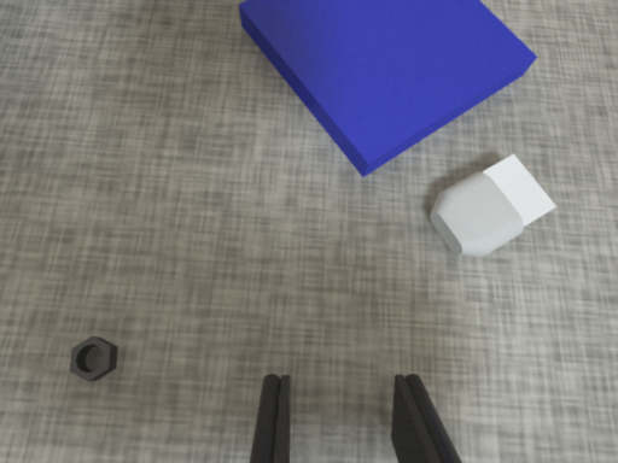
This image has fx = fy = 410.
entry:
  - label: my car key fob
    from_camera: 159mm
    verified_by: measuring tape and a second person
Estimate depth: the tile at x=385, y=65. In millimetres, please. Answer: 132
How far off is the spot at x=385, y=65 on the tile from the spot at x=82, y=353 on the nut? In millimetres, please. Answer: 122
